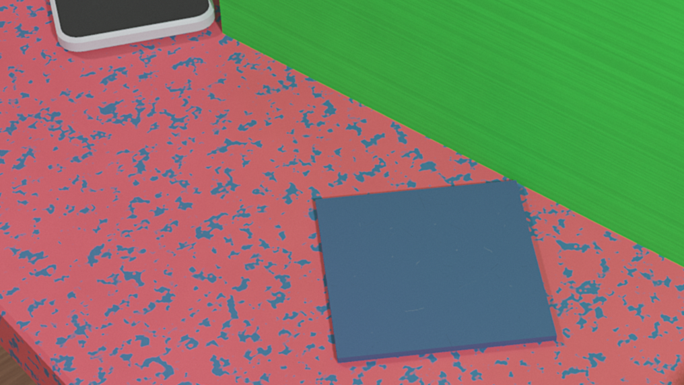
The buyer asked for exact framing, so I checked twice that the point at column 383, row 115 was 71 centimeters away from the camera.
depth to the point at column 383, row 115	71 centimeters.
